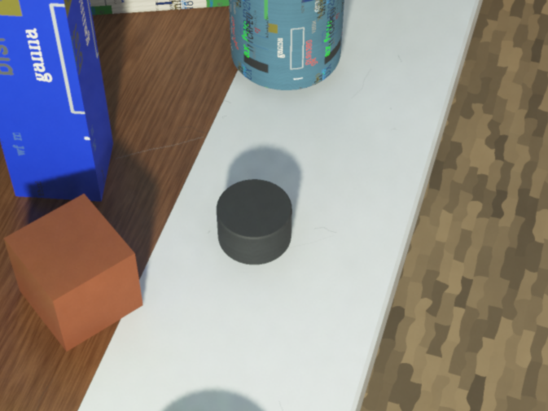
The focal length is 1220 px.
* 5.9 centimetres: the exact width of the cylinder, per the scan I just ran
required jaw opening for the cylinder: 5.9 centimetres
